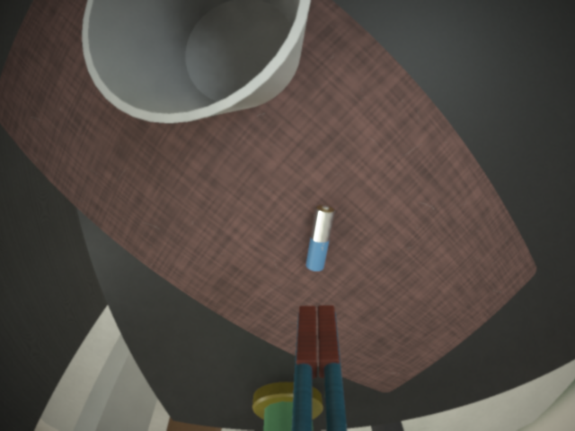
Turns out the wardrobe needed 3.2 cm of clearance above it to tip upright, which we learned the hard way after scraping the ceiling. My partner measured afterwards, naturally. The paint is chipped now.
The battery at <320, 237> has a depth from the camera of 20.1 cm.
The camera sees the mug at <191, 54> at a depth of 16.1 cm.
